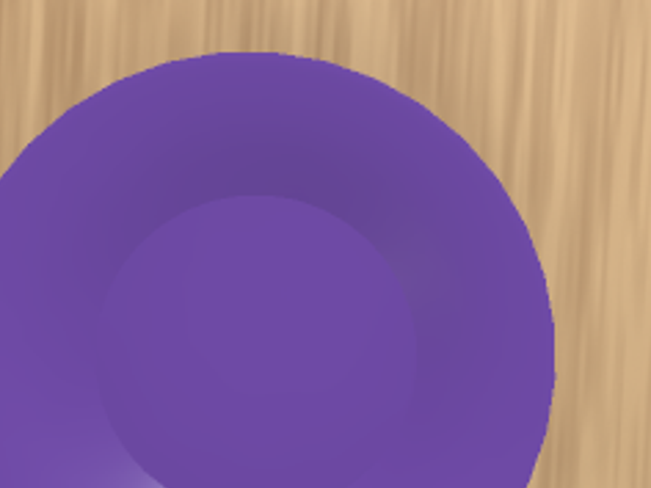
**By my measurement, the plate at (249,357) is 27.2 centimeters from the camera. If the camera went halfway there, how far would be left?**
It works out to 13.6 centimeters.

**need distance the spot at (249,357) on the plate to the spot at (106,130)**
7.2 centimeters

